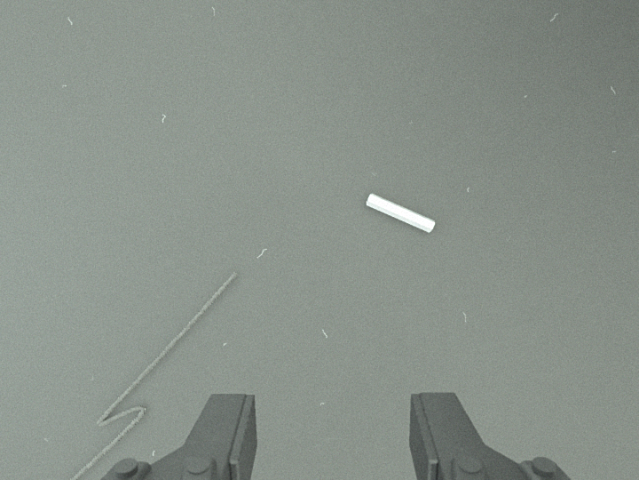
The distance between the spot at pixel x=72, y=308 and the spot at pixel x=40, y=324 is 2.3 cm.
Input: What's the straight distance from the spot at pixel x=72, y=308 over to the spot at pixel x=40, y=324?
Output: 2.3 cm
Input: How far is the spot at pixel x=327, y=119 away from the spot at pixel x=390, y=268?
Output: 11.5 cm
